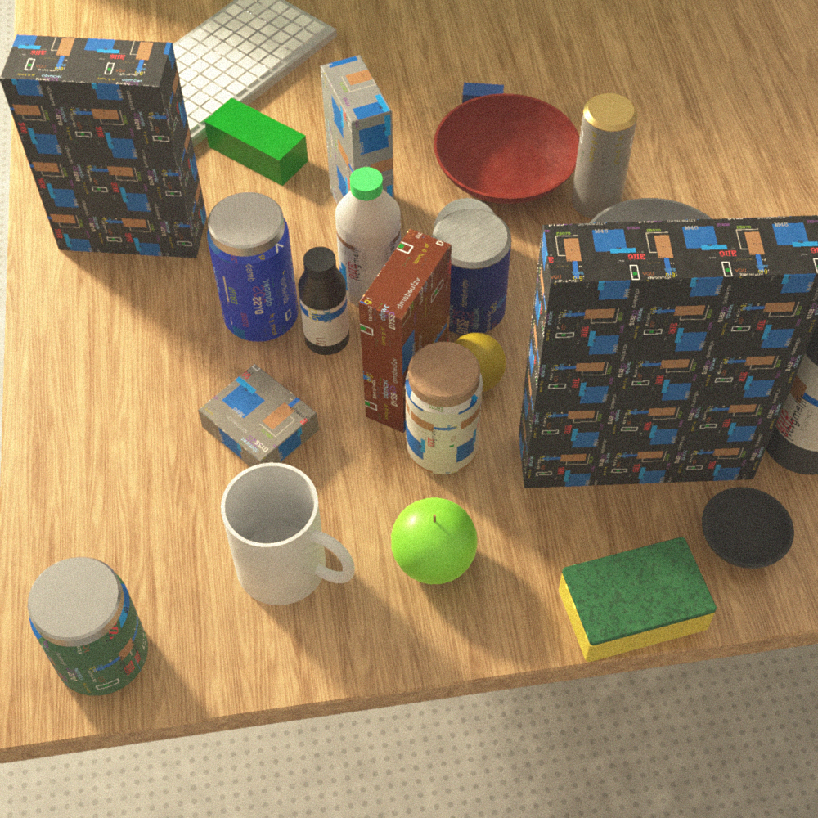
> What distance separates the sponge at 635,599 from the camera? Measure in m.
1.077 meters
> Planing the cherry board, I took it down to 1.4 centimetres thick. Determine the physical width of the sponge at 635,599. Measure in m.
0.08 meters
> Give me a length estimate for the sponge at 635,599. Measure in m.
0.117 meters
